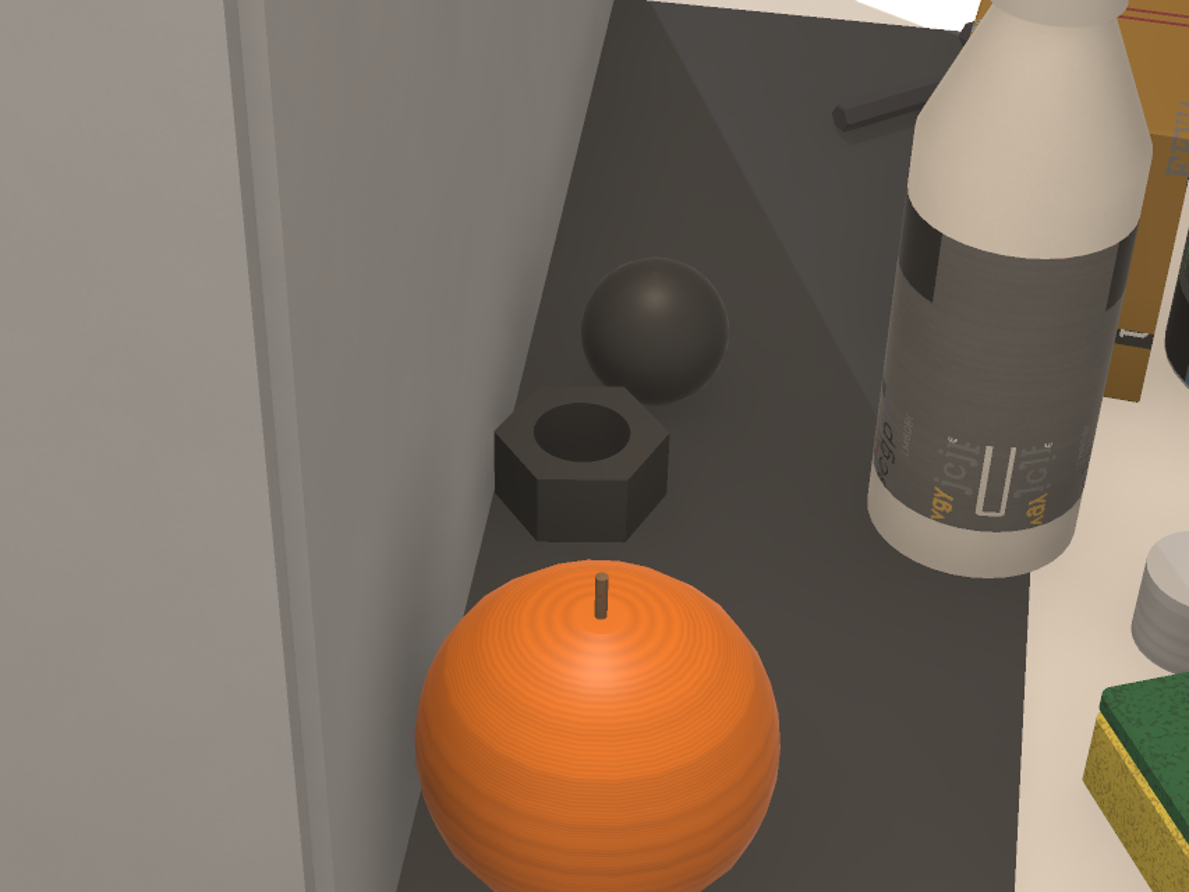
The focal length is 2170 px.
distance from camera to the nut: 53.5 centimetres
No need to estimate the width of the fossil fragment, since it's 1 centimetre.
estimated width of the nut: 4.3 centimetres
